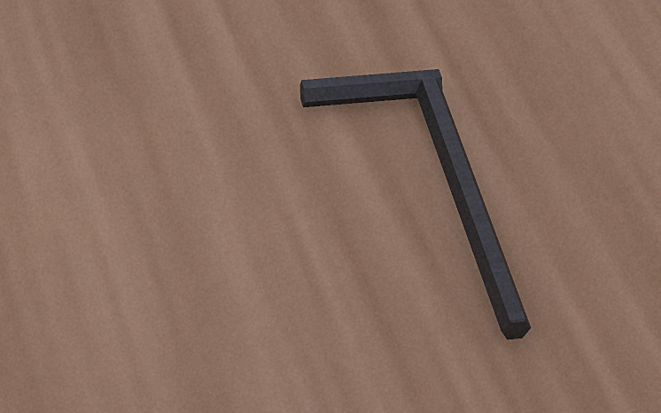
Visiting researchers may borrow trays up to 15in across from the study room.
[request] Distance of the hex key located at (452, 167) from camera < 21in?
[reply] Yes.
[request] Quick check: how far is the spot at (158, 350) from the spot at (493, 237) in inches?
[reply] Roughly 2in.
